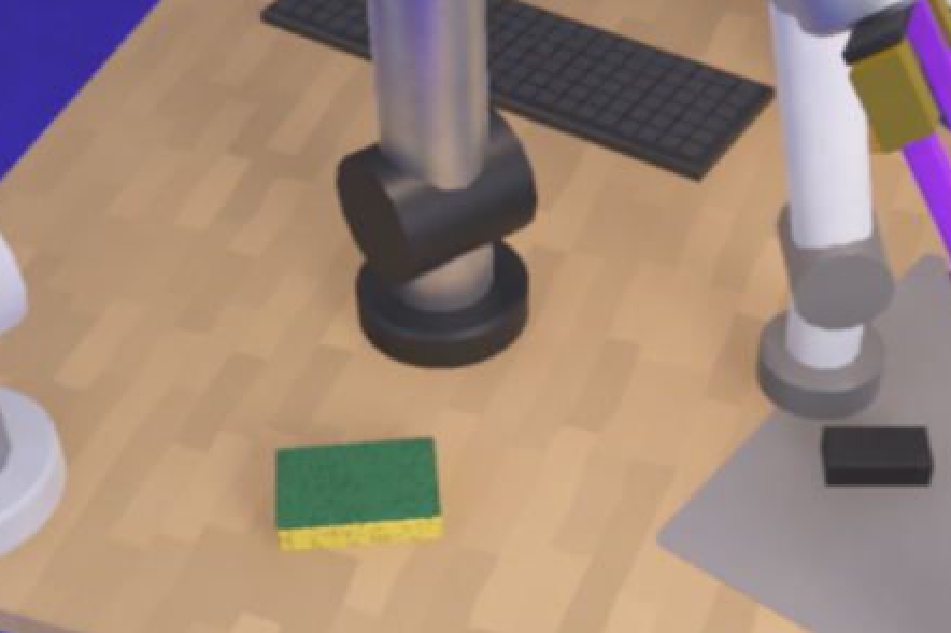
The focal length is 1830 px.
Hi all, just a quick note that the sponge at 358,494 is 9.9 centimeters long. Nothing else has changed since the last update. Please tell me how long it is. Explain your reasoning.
Real size = 9.9 cm (given)
There's nothing to calculate: the length is 9.9 cm.
